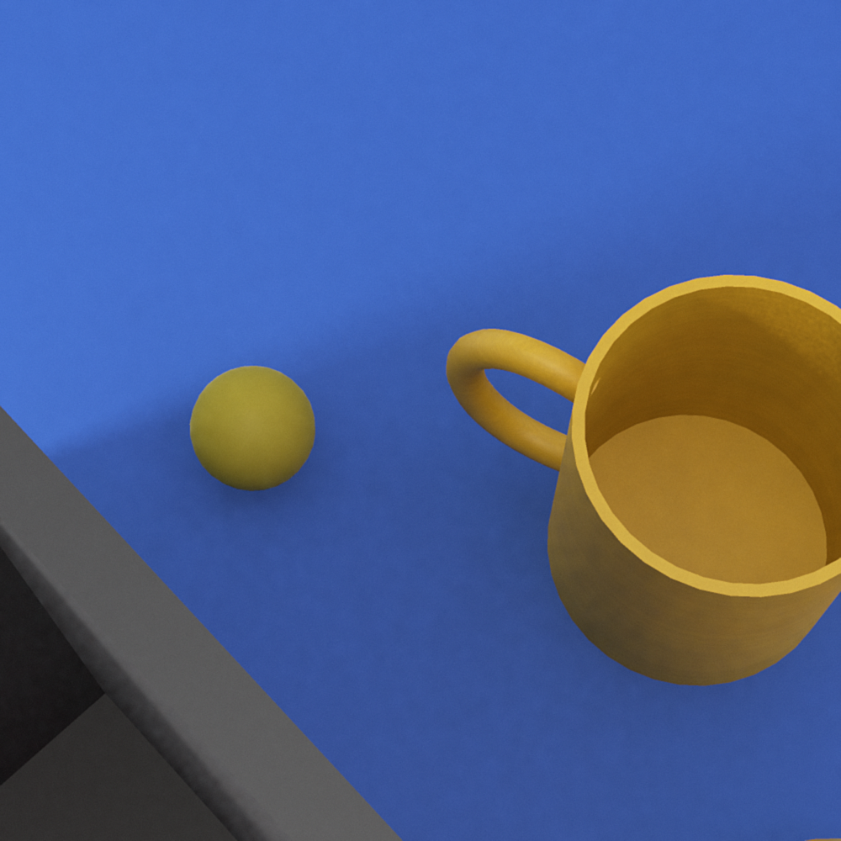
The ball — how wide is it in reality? 3.4 cm.
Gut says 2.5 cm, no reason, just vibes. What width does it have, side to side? 3.4 cm.
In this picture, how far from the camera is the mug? 54.2 cm.
